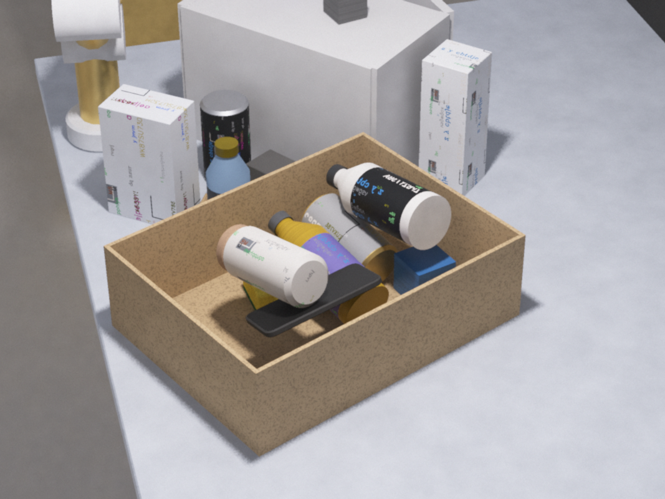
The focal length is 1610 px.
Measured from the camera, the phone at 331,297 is 1.83 meters away.
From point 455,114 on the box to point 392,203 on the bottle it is 0.24 meters.
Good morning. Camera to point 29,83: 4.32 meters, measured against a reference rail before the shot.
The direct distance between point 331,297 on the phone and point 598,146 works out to 0.63 meters.
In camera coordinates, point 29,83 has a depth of 4.32 meters.
